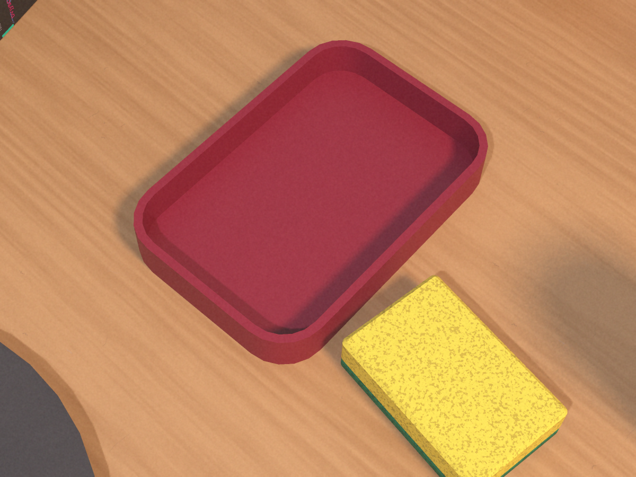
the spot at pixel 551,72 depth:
62.8 centimeters.
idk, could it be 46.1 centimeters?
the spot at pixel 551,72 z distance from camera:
62.8 centimeters.
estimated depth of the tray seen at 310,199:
57.8 centimeters.
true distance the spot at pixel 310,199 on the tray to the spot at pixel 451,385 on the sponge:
13.1 centimeters.
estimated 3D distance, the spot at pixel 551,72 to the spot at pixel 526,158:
6.2 centimeters.
